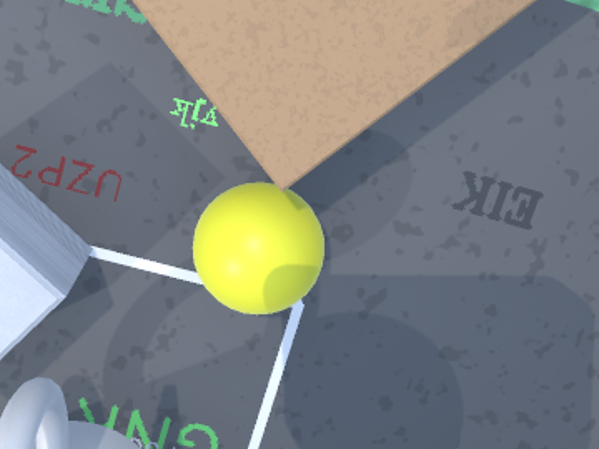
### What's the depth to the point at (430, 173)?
24.1 cm

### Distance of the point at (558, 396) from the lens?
26.8 cm

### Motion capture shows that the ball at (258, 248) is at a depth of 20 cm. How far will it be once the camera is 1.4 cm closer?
18.6 cm

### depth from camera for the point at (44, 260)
19.7 cm

